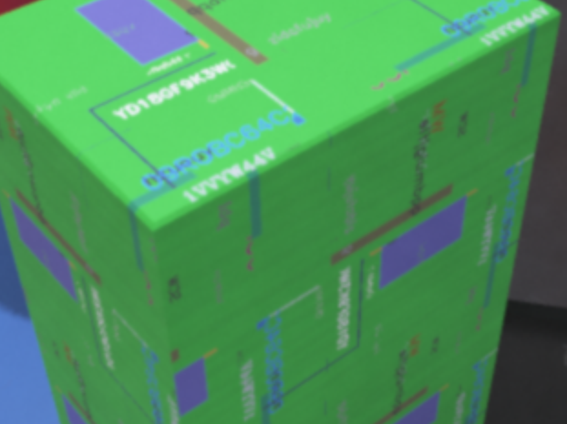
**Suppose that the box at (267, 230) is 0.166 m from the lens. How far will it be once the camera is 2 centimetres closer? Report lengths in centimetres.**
14.6 centimetres.

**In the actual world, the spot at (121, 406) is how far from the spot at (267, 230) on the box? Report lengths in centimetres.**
6.1 centimetres.

